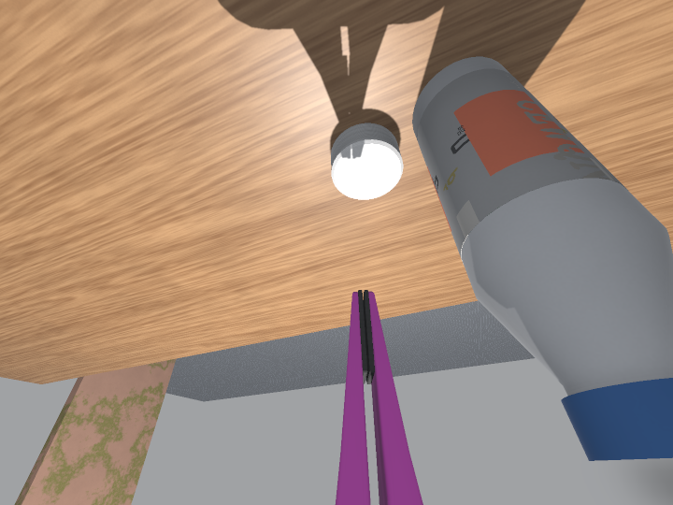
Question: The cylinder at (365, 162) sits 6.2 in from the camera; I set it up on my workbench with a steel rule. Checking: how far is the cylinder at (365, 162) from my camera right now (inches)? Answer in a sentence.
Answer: It's 6.2 in away.

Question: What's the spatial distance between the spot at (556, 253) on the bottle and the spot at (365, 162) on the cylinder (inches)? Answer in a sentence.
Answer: I get 4.2 in.

